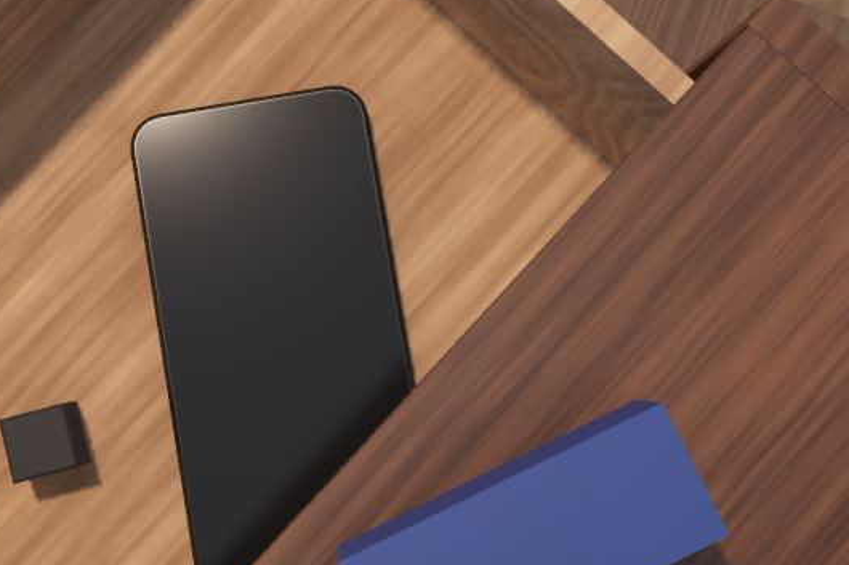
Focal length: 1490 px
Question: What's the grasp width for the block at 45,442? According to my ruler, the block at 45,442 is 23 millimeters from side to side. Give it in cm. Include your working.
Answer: Physical span ≈ 2.3 cm, as given
Answer: 2.3 cm
